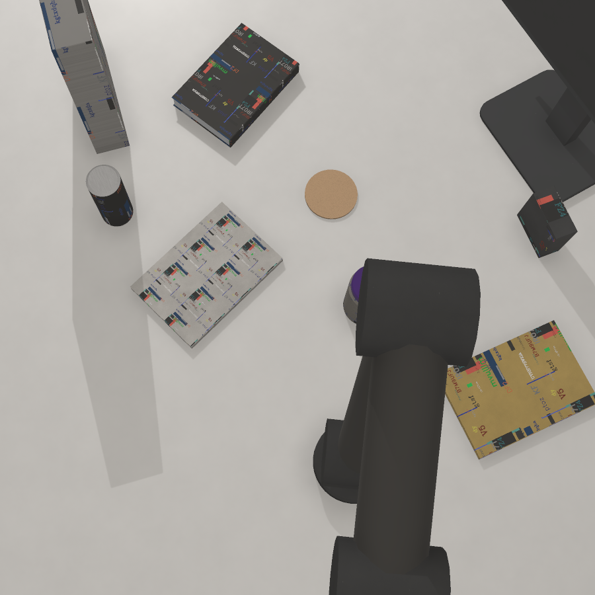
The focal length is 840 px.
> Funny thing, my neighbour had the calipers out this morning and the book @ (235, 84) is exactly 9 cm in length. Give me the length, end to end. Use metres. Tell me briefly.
0.09 m.
